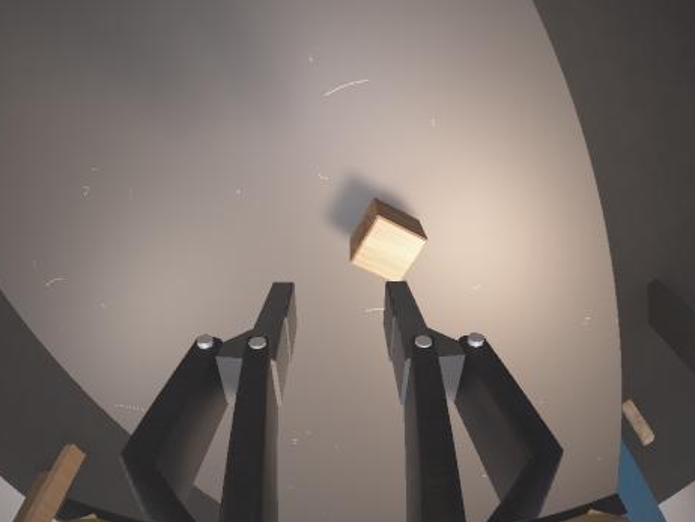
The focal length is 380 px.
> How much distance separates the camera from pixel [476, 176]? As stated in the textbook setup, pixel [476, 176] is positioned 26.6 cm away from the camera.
26.6 cm.
